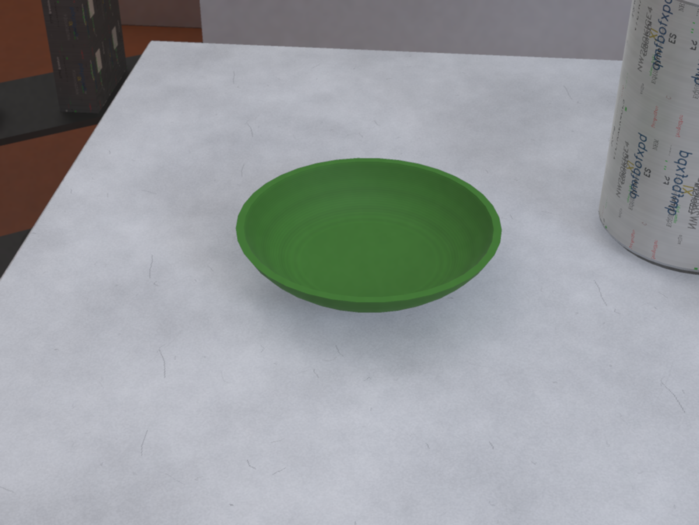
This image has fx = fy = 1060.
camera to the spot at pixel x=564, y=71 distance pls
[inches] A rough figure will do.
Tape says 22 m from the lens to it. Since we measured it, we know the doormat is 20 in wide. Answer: I think there's been a mix-up: it looks like 22 in, not 22 m.
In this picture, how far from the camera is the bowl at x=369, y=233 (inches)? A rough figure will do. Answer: Somewhere near 17 in.
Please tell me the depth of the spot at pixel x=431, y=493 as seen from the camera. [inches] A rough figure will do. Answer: Around 12 in.
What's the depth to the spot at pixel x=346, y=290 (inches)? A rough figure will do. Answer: 15 in.
